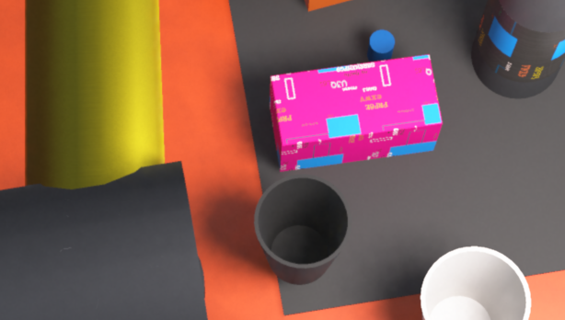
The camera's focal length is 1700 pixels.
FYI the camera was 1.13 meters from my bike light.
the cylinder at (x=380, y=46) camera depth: 1.42 meters.
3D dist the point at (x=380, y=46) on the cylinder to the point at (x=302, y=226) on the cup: 0.16 meters.
